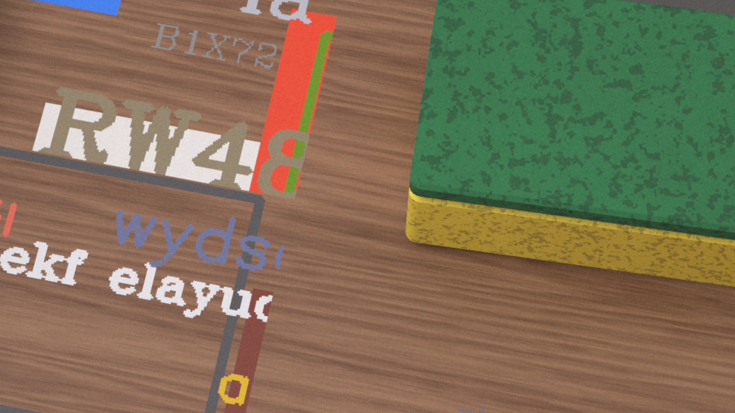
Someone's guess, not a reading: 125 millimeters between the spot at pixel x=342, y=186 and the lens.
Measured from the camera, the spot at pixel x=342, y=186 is 618 millimeters away.
